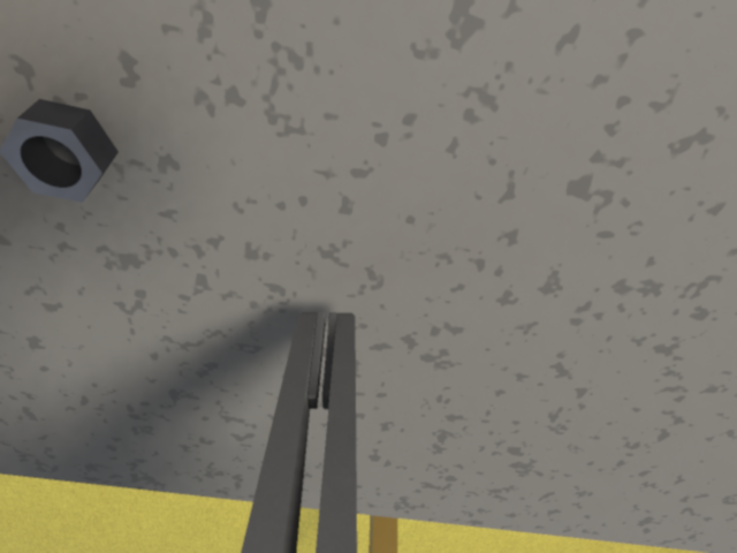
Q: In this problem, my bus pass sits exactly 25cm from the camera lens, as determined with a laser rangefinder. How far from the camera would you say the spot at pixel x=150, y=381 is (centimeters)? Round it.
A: 16cm
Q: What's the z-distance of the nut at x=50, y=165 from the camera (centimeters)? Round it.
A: 11cm
